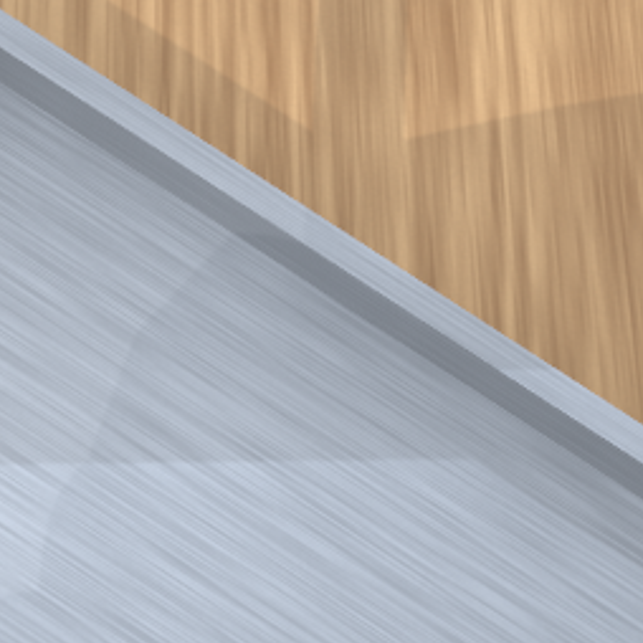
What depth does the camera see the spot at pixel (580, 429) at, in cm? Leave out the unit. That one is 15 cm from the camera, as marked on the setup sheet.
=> 15
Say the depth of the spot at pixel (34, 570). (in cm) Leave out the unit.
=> 14.3
